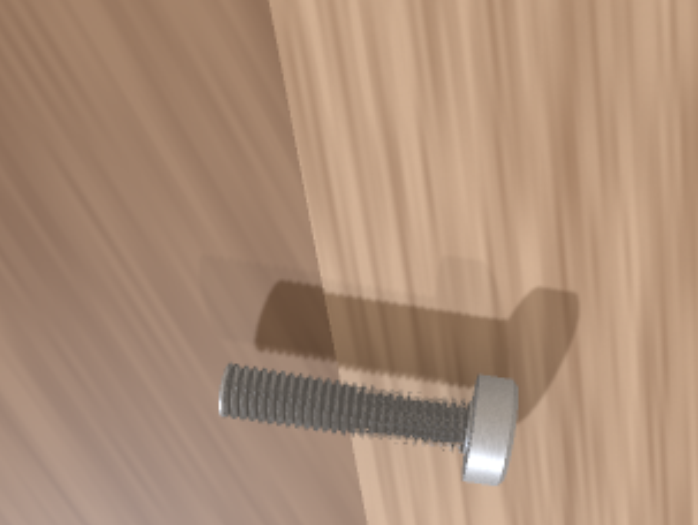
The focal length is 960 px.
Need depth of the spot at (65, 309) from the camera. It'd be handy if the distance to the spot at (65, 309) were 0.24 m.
About 0.217 m
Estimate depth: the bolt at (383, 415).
About 0.196 m
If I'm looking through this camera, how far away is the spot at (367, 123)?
About 0.196 m
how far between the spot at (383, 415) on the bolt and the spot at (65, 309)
About 0.074 m
